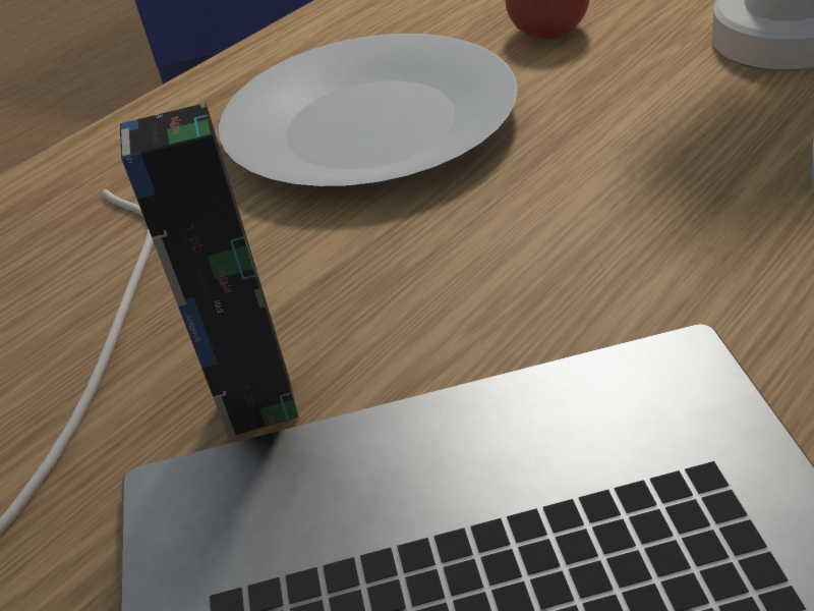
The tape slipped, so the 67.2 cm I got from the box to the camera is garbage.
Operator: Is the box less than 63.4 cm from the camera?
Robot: Yes.
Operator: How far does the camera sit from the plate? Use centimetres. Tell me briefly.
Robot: The range from the camera to the plate is 83.2 cm.
